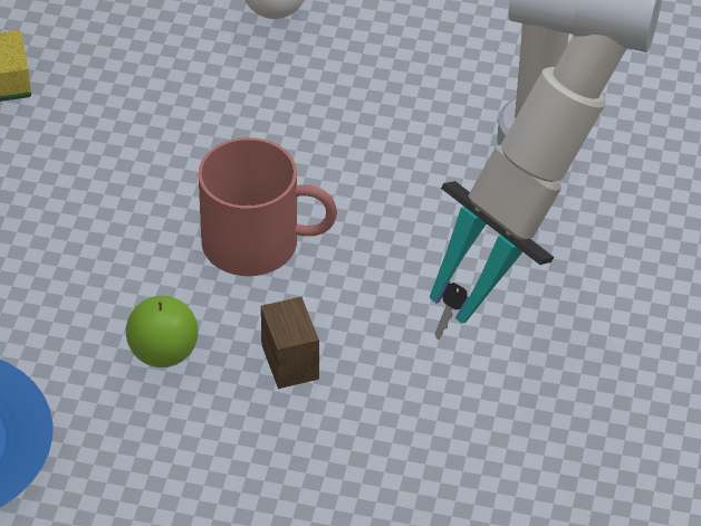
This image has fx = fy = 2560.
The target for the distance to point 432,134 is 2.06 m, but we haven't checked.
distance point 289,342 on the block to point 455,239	0.18 m
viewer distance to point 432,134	2.44 m
